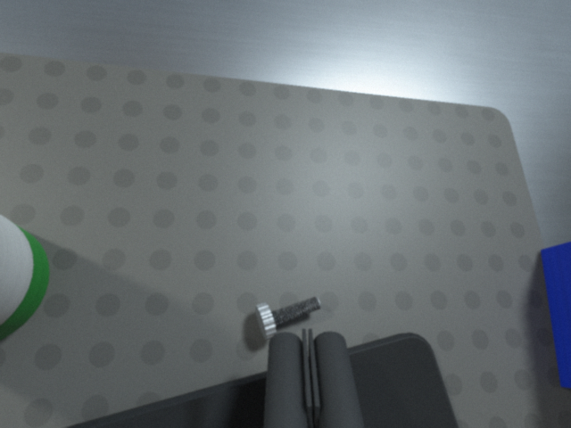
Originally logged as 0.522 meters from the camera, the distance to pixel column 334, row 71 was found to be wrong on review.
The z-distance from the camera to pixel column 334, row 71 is 0.208 meters.
